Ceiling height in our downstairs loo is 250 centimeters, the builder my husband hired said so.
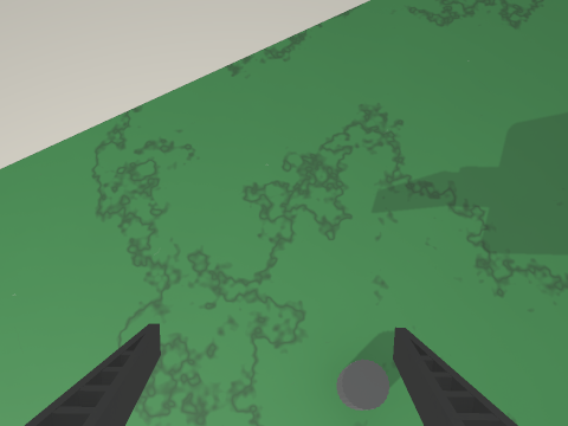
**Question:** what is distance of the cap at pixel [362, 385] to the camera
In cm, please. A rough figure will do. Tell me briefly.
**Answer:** 24 centimeters from the camera.

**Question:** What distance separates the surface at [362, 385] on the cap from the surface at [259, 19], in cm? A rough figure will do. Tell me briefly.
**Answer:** Roughly 140 centimeters.

